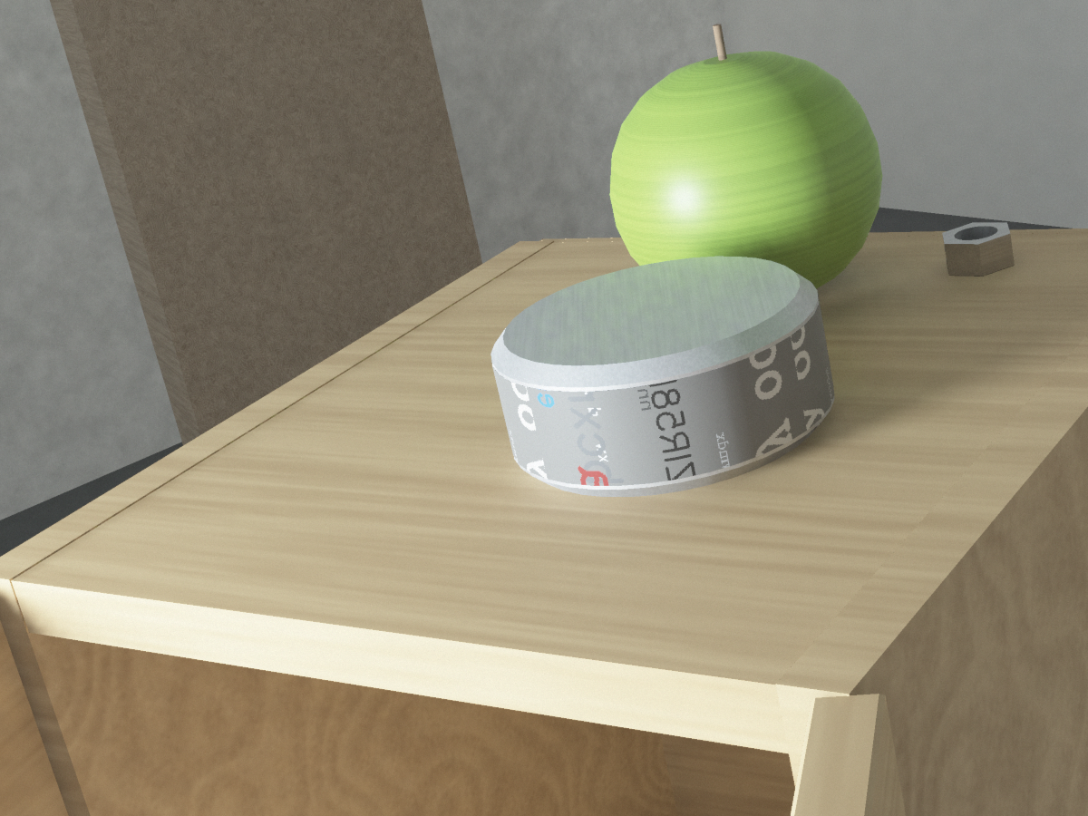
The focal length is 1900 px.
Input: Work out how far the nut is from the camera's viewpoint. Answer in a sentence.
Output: It's about 21.9in away.
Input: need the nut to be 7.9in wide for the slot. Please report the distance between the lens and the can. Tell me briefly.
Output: About 17.6in.
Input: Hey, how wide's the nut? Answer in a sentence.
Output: I'd estimate 0.8in.
